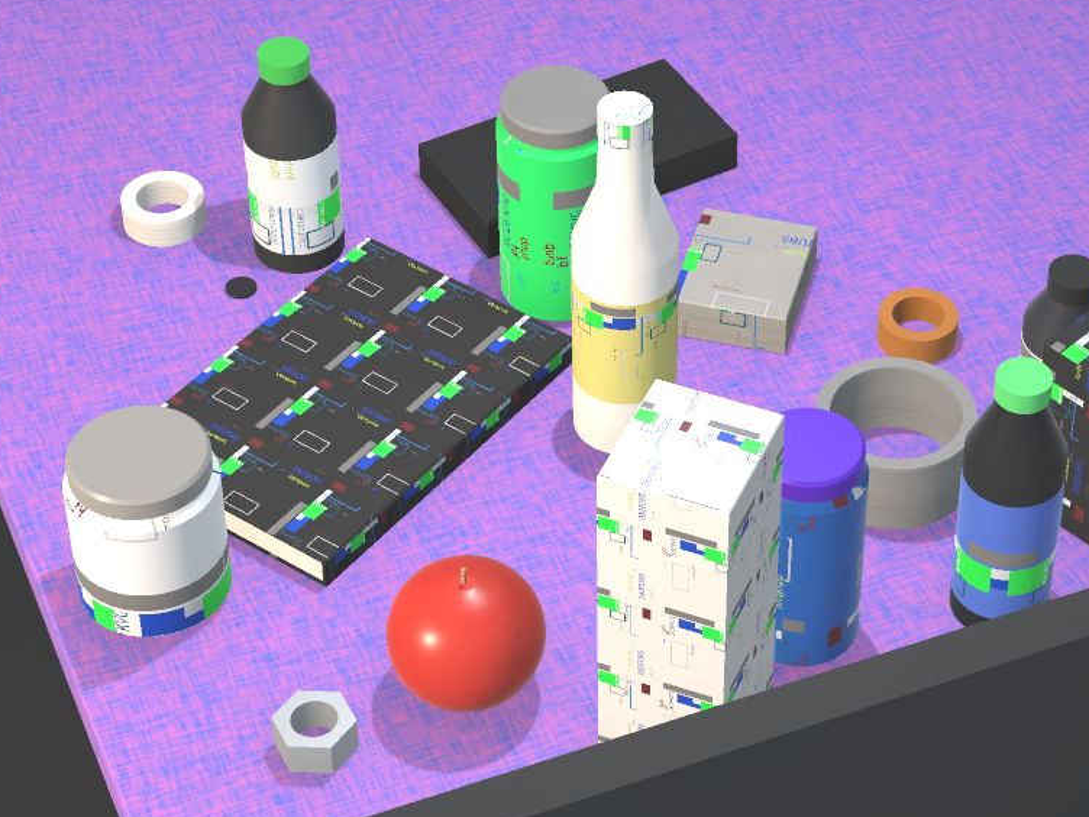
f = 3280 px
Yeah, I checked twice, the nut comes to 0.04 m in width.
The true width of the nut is 0.04 m.
